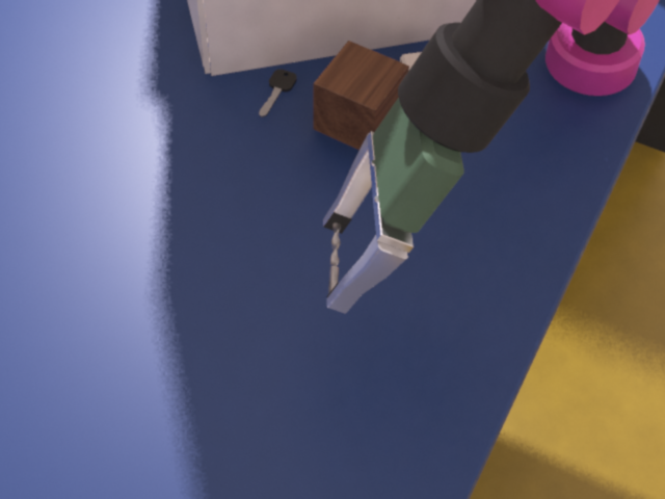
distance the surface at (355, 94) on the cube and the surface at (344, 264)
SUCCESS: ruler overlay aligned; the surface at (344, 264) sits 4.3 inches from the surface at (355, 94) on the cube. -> 4.3 inches
